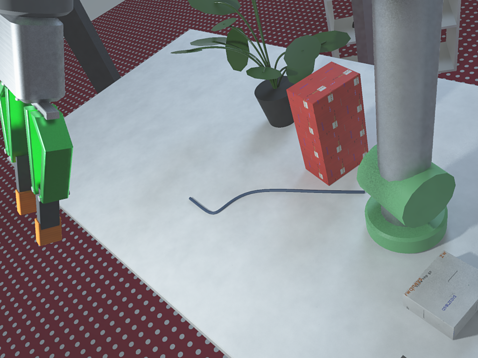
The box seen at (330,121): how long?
Somewhere around 7.5 inches.
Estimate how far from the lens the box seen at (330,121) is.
Looks like 27.2 inches.
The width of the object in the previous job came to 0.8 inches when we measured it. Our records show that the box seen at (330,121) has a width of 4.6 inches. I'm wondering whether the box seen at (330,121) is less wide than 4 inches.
nope
